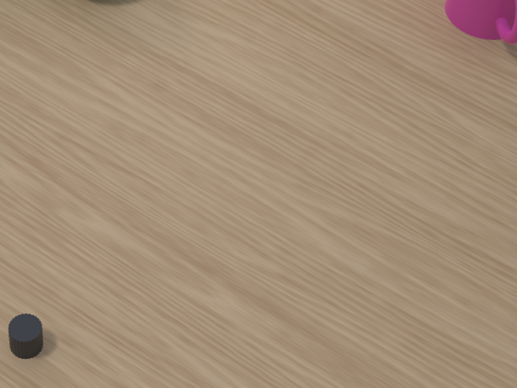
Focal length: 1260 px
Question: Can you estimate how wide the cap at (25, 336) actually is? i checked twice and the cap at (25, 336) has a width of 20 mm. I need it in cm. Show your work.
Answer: Physical span ≈ 2.0 cm (given)
No estimate is needed, so the answer is 2.0 cm.
